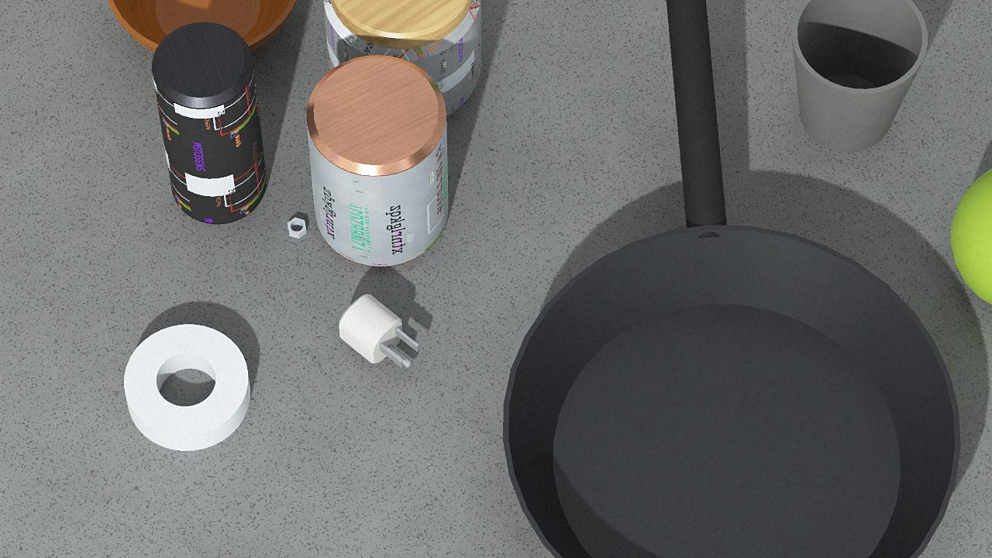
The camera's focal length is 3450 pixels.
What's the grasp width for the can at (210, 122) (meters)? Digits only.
0.05
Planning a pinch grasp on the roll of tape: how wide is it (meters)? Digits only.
0.07
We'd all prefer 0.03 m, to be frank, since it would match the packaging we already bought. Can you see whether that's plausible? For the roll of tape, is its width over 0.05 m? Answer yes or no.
yes
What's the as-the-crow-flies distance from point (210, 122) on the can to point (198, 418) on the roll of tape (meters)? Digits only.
0.16
